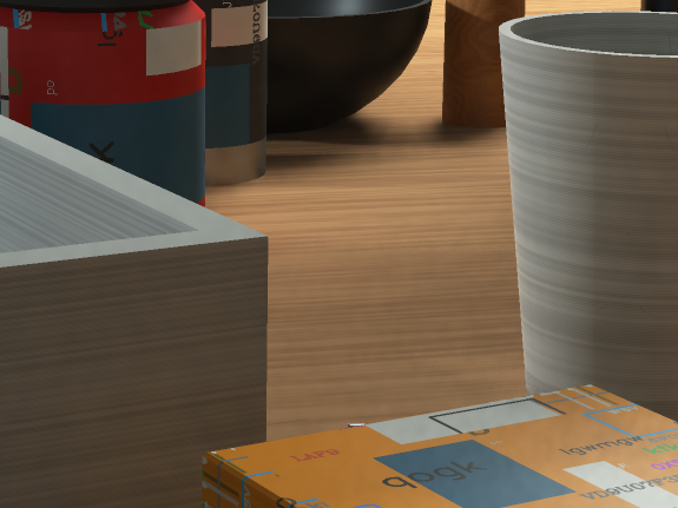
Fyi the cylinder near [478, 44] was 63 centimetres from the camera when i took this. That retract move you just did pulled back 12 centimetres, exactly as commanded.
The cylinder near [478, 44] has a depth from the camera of 63 centimetres.
